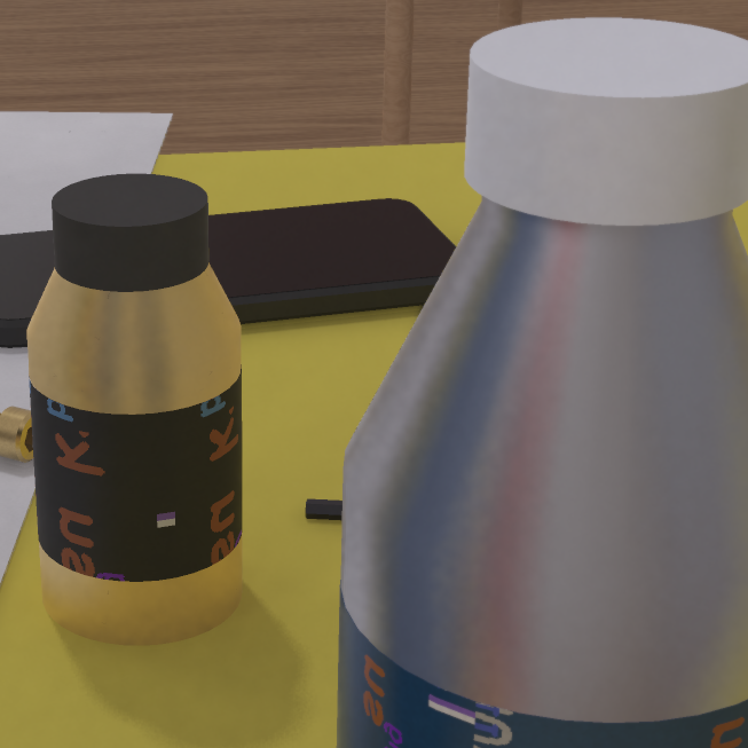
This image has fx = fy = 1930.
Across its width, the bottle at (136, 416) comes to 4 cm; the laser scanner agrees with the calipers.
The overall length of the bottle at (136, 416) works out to 9 cm.
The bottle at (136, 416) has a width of 4 cm.
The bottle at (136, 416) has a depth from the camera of 36 cm.
